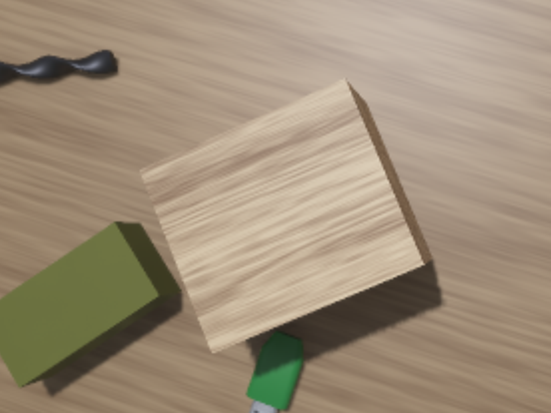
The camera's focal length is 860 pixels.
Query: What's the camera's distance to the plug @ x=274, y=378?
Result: 26.4 cm.
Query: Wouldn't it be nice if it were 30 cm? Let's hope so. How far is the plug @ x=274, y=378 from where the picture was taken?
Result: 26.4 cm.
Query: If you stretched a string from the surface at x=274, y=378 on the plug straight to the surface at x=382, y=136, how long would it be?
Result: 8.1 cm.
